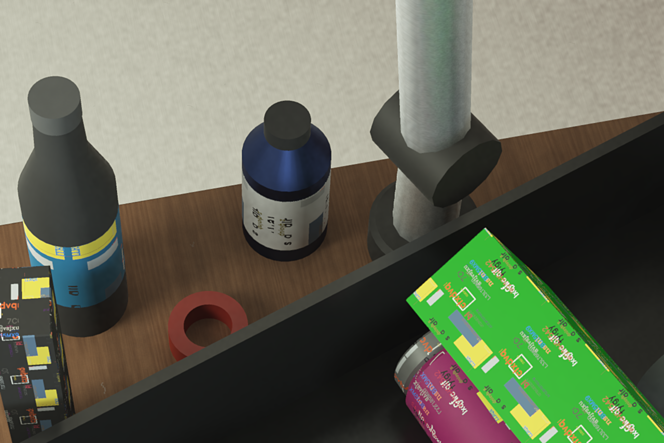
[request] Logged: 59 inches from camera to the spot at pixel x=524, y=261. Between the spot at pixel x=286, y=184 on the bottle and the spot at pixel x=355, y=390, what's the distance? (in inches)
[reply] Approx. 6.4 inches.
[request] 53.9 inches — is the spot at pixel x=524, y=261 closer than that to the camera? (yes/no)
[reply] No.
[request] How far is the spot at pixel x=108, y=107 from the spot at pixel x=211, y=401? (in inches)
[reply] Approx. 51.2 inches.
